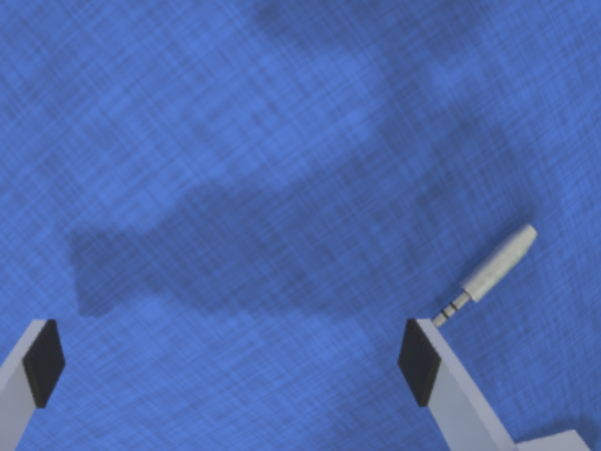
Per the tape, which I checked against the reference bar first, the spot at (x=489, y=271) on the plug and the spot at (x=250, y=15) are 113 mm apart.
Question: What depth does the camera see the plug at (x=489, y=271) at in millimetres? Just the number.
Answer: 146

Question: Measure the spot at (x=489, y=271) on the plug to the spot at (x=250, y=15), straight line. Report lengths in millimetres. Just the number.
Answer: 113

